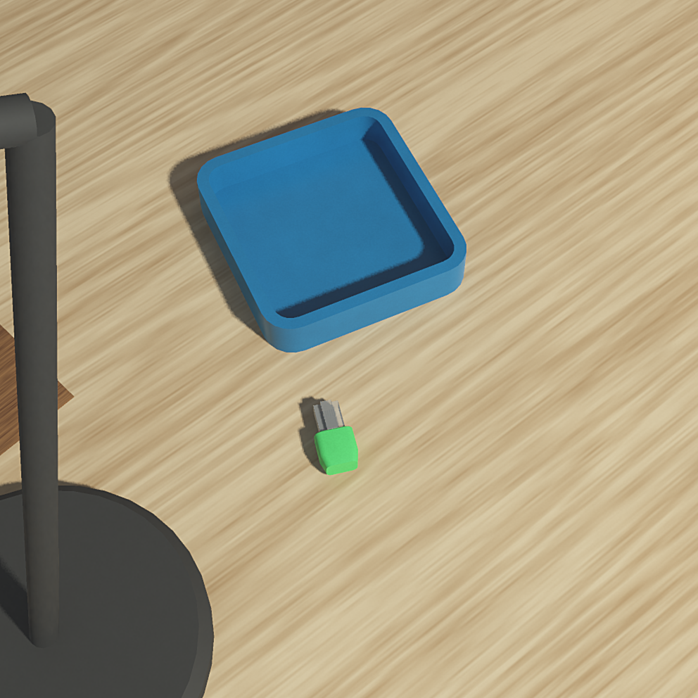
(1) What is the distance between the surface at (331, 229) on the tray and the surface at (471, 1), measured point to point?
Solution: 18.1cm
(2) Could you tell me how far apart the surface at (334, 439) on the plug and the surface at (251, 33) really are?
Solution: 26.6cm
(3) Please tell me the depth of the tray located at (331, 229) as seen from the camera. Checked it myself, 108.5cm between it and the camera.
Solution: 108.5cm
